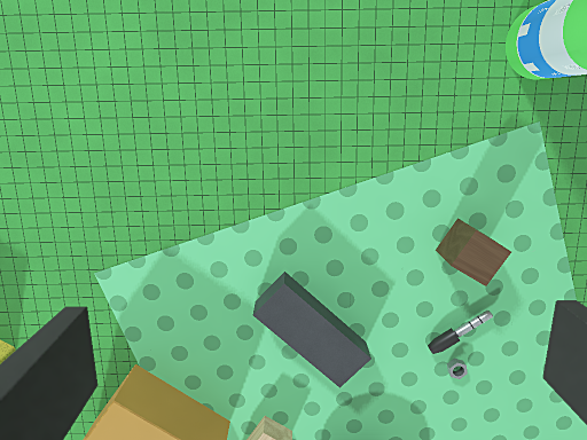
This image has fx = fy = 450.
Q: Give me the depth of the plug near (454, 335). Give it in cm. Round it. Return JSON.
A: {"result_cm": 33}
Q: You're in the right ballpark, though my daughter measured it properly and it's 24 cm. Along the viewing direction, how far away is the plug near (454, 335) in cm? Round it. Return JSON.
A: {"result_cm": 24}
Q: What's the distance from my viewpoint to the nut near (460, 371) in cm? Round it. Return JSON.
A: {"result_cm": 25}
